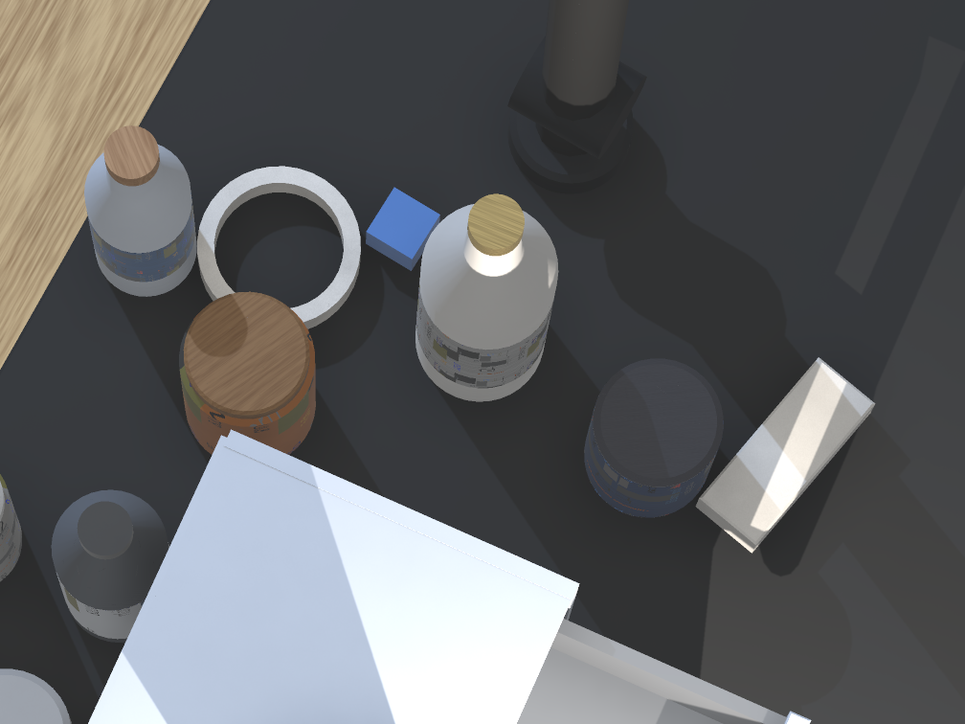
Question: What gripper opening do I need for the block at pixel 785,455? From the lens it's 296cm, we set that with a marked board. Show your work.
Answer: Distance from the camera = 296.0 cm (from the question)
Edge pixels: (756, 430), (814, 479)
Size in the image = √((814 - 756)² + (479 - 430)²) = 76 px
Focal length ≈ 5110 px
True size = distance from the camera · size in the image / focal length = 296.0 · 76 / 5110 = 4.4 cm
